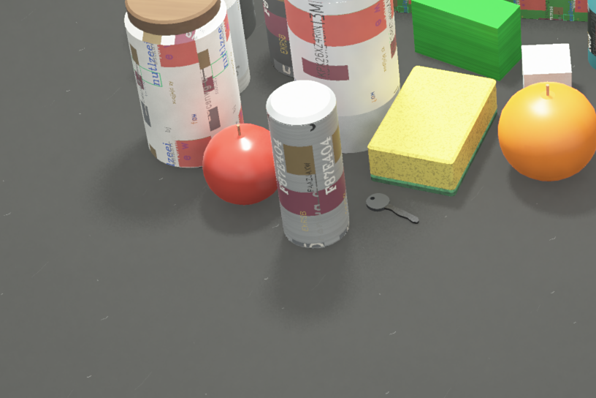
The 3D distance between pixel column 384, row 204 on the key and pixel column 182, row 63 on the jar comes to 0.2 meters.
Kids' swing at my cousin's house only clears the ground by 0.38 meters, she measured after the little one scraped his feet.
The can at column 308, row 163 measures 0.05 meters across.
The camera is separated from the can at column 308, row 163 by 1.43 meters.
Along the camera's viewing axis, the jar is 1.5 meters out.
